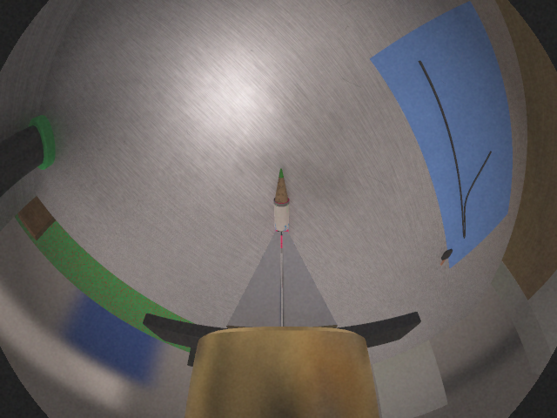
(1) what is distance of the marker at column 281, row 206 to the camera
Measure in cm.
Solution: It's roughly 18.6 cm from the lens.
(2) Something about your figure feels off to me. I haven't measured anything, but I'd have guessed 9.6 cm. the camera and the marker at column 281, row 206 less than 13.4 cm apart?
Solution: No.
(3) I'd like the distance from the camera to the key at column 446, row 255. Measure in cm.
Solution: The depth is 26.6 cm.
